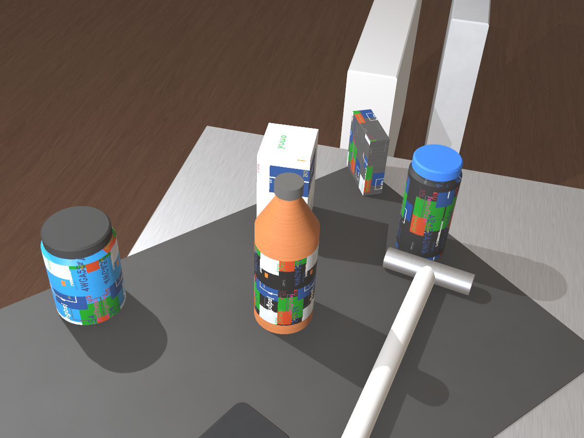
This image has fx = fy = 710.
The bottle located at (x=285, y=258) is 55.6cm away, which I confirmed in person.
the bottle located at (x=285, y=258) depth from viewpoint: 55.6cm
